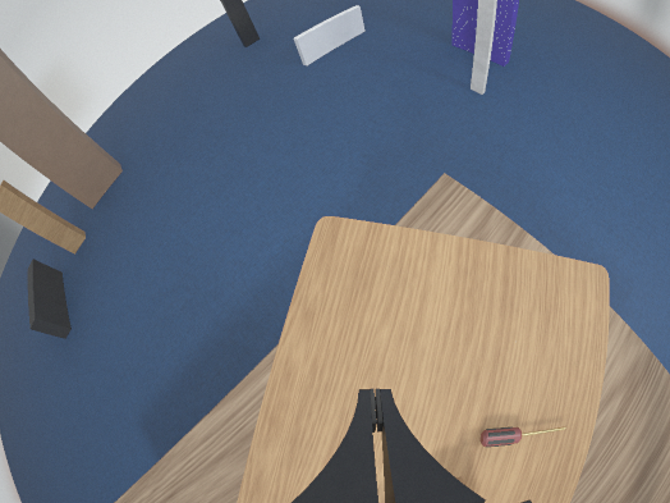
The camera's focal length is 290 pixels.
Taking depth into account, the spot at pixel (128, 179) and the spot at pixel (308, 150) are 1457 mm apart.
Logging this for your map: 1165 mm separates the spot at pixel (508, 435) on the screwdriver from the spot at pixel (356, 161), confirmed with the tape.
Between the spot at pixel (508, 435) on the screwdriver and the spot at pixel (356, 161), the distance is 1165 mm.
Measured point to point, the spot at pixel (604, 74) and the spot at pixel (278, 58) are 2421 mm apart.
